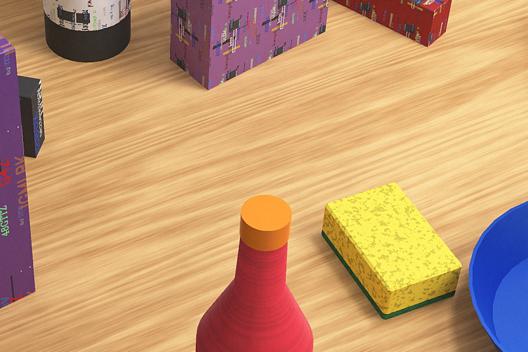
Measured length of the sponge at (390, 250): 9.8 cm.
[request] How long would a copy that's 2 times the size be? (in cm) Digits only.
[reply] 19.6
